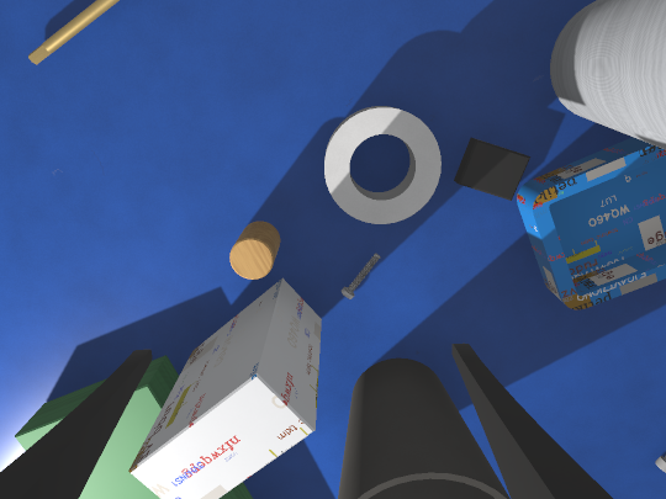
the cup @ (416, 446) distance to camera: 21 cm
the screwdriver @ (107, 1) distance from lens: 22 cm
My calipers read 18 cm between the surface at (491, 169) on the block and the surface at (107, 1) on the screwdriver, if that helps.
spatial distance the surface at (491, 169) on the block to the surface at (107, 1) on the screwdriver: 18 cm
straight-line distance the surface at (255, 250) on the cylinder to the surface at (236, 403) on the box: 7 cm
